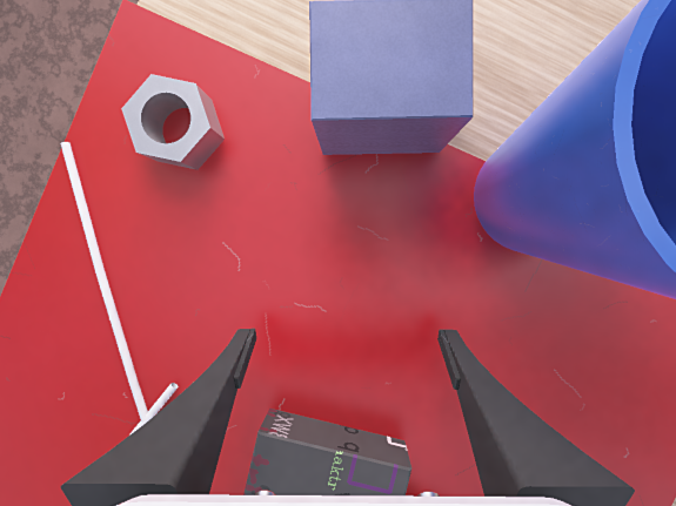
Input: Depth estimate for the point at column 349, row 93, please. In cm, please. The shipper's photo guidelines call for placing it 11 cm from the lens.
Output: Looks like 11.7 cm.
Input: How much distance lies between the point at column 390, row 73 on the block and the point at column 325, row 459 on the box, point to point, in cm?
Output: The distance is about 14.5 cm.
